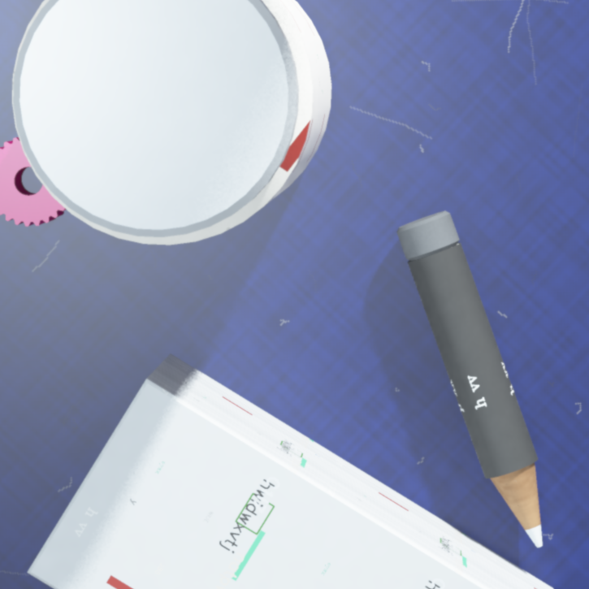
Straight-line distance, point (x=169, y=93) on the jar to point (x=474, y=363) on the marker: 16.6 cm.
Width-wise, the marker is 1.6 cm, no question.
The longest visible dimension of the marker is 9.9 cm.
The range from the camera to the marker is 78.8 cm.
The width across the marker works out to 1.6 cm.
